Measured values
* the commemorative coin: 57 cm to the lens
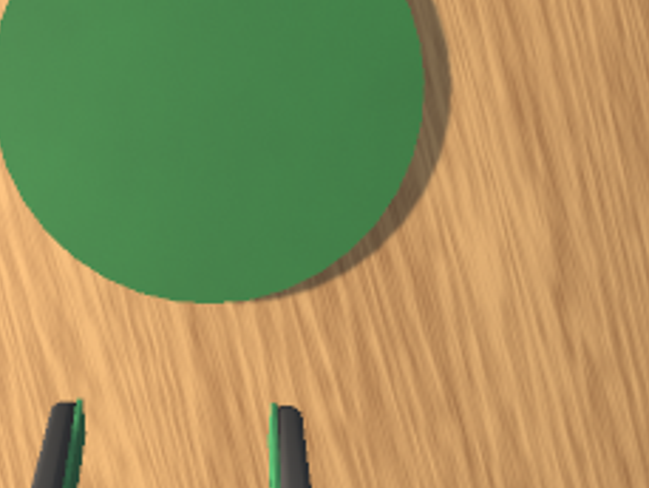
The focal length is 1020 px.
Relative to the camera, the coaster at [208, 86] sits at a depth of 22.3 cm.
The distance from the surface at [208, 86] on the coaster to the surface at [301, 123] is 2.2 cm.
